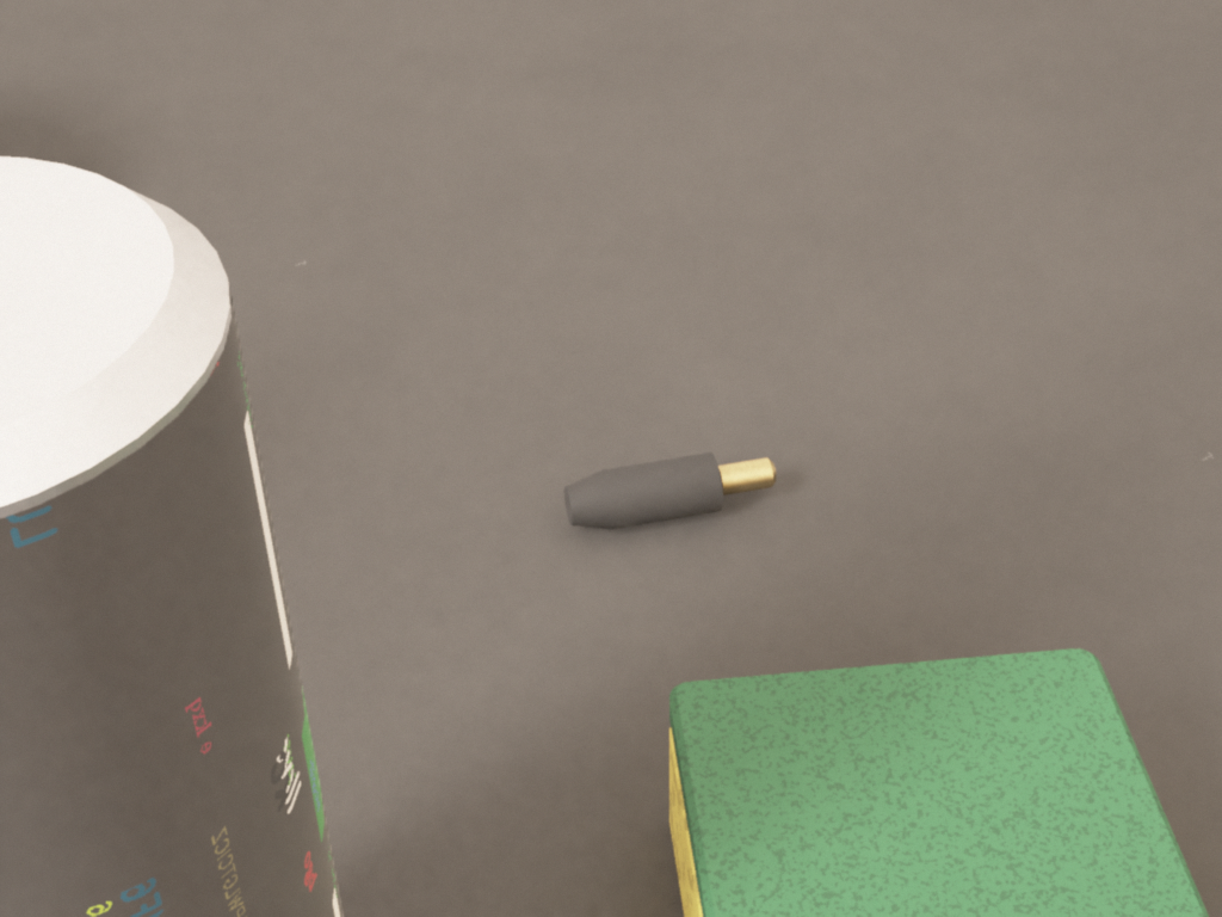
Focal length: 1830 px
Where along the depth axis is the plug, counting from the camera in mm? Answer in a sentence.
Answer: The camera is 323 mm from the plug.
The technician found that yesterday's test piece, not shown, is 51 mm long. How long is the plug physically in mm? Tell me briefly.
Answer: close to 39 mm
